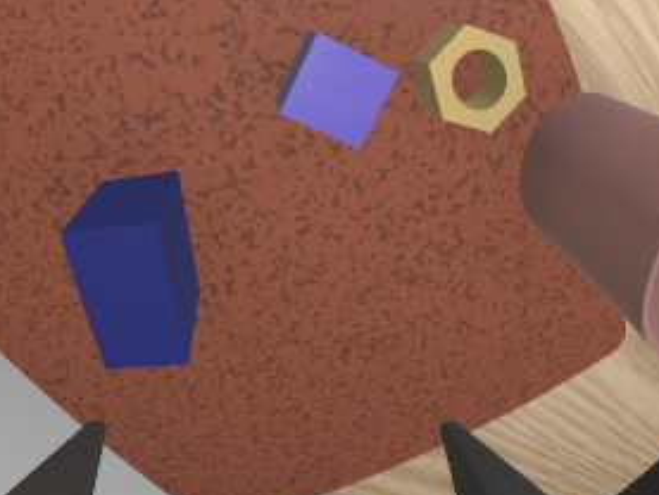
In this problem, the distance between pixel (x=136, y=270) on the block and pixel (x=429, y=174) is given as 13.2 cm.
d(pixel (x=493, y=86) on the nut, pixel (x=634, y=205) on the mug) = 7.6 cm.
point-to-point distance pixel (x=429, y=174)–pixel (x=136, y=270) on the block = 13.2 cm.
